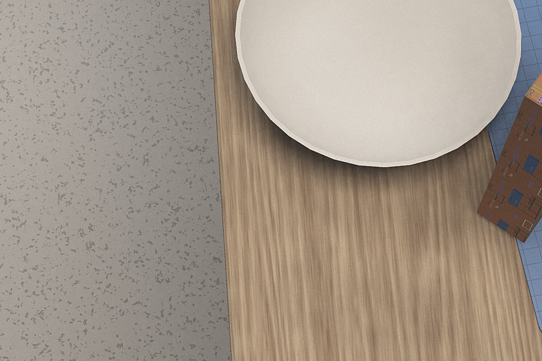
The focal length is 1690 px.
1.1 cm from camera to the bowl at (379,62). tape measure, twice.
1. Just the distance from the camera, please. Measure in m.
That 1.1 cm doesn't fit this picture. I'd estimate 1.135 meters.
